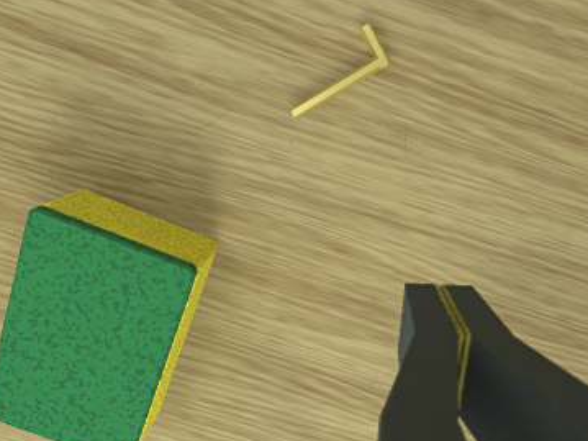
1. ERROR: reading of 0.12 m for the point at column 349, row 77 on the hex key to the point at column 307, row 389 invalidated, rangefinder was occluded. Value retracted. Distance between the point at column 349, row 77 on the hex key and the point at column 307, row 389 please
Approximately 0.153 m
